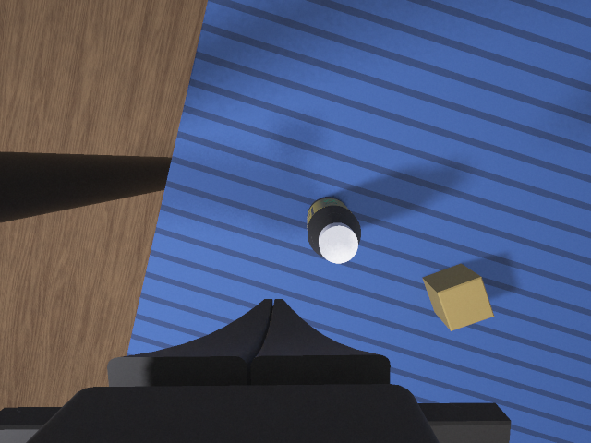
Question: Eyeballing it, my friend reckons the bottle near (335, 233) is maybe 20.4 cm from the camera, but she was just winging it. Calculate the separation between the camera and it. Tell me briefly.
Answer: Around 24.9 cm.

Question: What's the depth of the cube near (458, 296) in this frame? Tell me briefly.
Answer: I'd estimate 33.8 cm.

